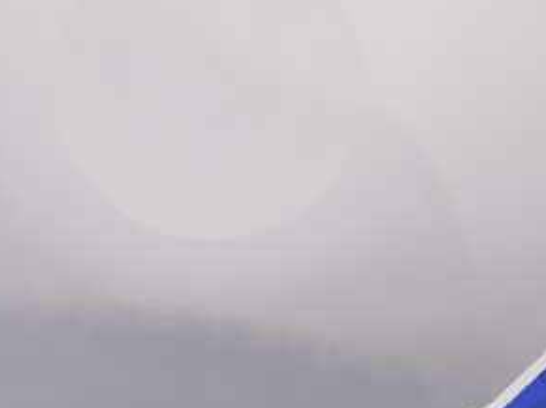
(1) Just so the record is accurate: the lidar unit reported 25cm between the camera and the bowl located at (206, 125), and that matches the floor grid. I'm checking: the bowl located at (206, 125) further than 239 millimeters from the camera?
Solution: yes
